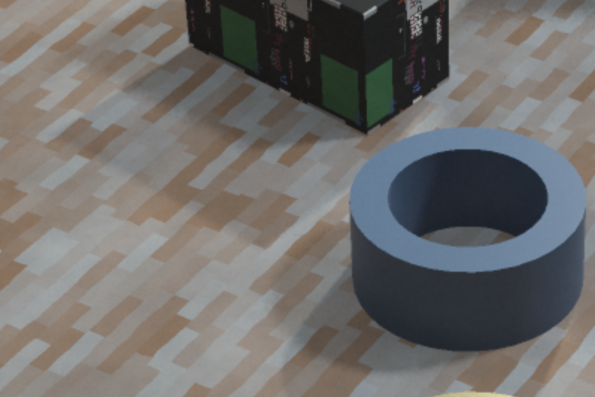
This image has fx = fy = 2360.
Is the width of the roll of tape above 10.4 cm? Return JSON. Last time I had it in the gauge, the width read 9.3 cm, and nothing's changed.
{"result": false}
